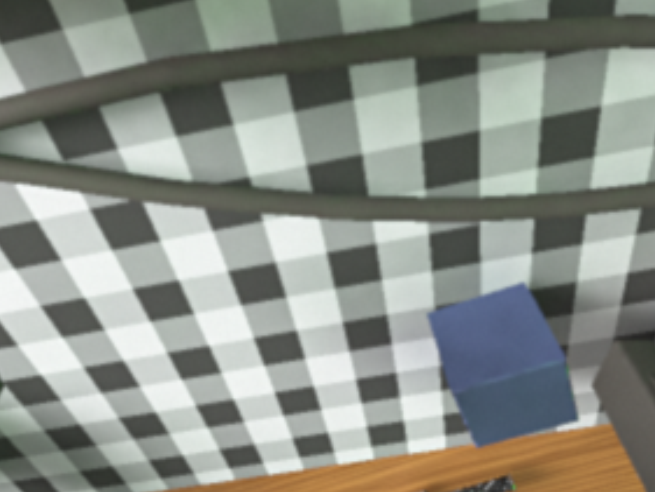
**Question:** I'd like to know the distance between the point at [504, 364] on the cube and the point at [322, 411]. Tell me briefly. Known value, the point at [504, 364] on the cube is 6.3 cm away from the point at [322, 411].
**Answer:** I get 6.3 cm.

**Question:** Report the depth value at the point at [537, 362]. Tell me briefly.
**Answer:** The camera is 11.9 cm from the point at [537, 362].

